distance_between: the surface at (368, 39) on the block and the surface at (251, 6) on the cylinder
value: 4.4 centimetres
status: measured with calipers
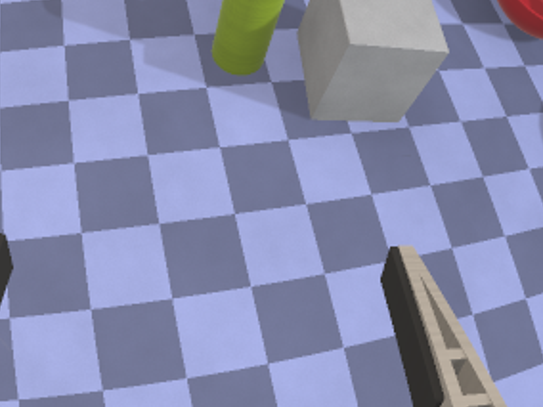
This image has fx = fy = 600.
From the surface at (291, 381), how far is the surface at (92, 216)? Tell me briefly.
9.1 centimetres
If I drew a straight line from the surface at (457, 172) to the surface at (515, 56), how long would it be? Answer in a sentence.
It comes to 8.8 centimetres.
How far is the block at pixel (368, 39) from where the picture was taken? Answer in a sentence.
It's 20.5 centimetres away.
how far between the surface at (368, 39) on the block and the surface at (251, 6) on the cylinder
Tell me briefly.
Straight line: 4.4 centimetres.
